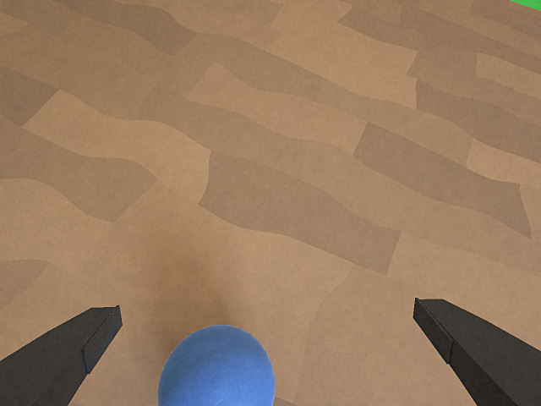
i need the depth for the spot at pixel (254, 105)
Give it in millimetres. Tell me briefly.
The camera is 350 mm from the spot at pixel (254, 105).

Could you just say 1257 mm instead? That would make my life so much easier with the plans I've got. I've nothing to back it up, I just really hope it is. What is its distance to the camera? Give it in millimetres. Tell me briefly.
It's 350 mm away.

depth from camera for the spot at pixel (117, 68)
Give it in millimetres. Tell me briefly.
Roughly 351 mm.

